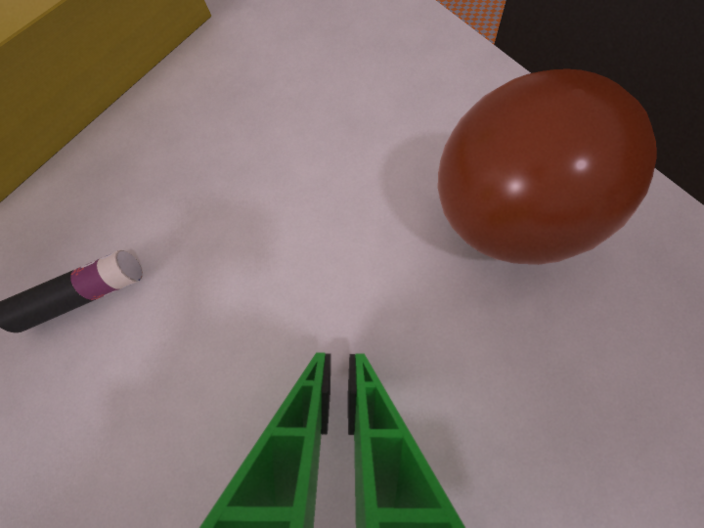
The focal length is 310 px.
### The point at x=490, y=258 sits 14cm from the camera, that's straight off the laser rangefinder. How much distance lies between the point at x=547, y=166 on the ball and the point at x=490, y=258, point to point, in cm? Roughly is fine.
6cm

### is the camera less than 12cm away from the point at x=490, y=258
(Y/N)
N

